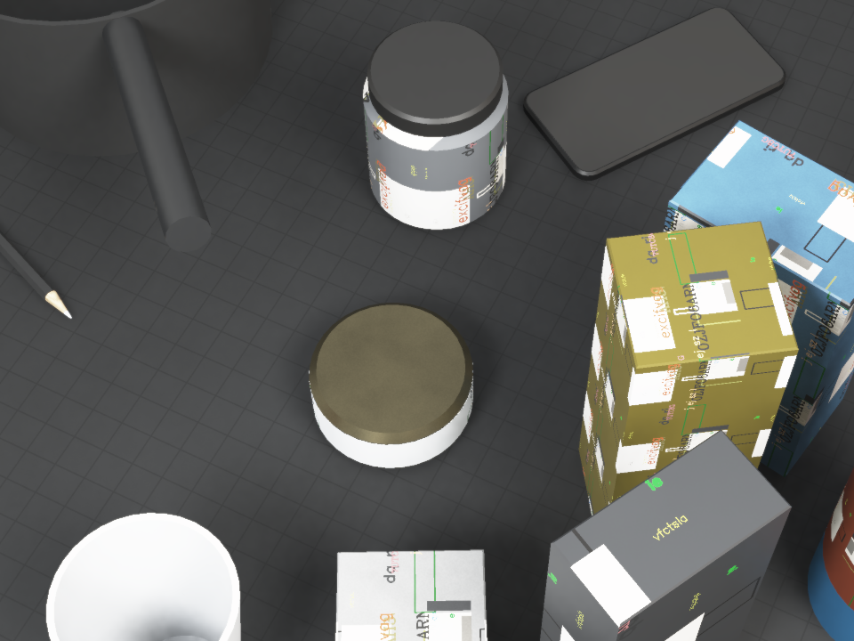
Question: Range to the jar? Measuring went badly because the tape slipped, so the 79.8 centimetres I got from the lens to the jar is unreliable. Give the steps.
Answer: Physical size ~ 7.6 cm
Edge pixels: (366, 125), (506, 125)
Apparent size = 506 - 366 = 140 px
Focal length ~ 1580 px
Depth = focal length * physical size / apparent size = 1580 * 7.6 / 140 = 85.8 cm
